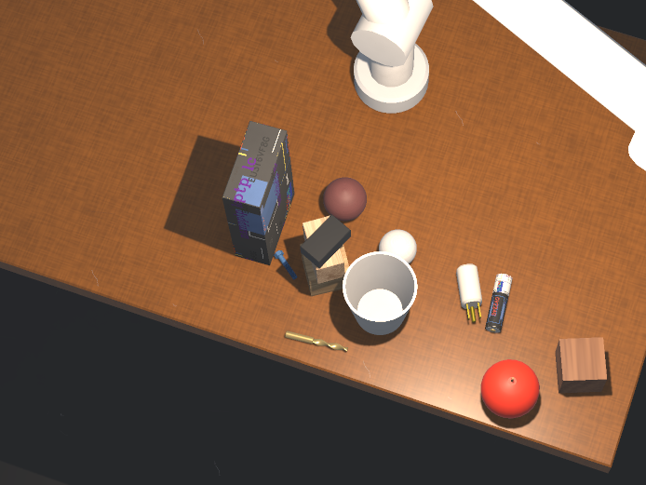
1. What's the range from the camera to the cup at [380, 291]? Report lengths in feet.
6
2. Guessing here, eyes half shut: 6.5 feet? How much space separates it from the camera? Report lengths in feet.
6
